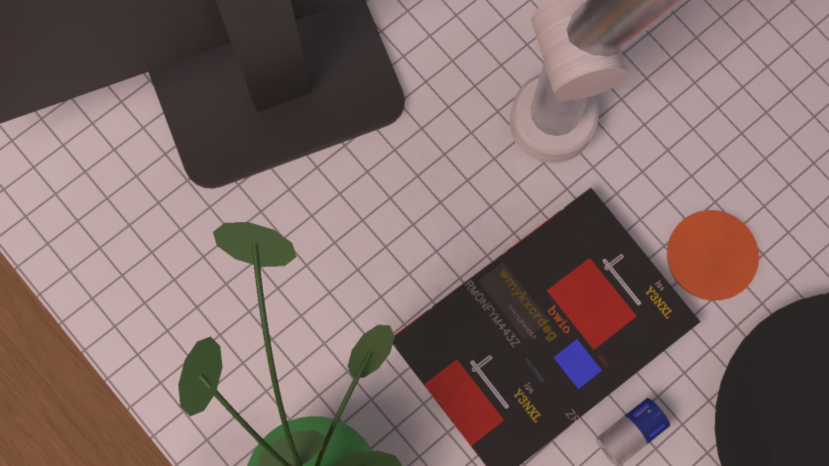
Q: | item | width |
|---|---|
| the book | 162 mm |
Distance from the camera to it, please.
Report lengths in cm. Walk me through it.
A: True size ≈ 16.2 cm (from the question)
Endpoints: (490, 264), (599, 402)
Size in pixels = sqrt((599 - 490)^2 + (402 - 264)^2) = 176 px
Focal length ≈ 1200 px
Depth = focal length * true size / size in pixels = 1200 * 16.2 / 176 = 110.5 cm
